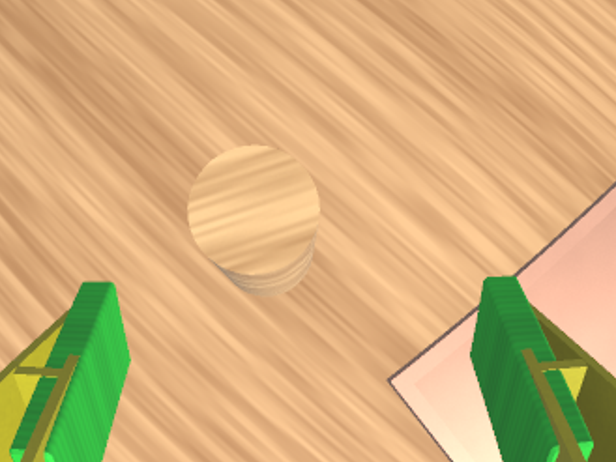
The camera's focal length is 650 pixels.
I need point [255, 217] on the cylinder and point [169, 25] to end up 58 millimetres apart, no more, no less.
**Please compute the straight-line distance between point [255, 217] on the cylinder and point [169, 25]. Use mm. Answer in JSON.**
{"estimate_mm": 131}

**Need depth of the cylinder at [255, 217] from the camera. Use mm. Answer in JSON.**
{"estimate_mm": 172}

